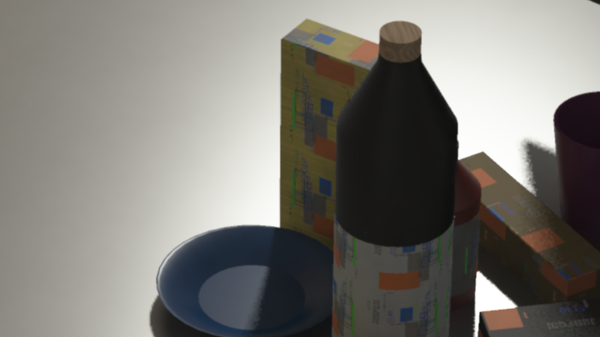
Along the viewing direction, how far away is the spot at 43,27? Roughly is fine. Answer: approximately 2.8 meters
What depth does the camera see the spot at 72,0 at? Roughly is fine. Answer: approximately 2.9 meters
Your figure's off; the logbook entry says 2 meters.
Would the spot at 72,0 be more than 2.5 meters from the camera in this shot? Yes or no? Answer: no
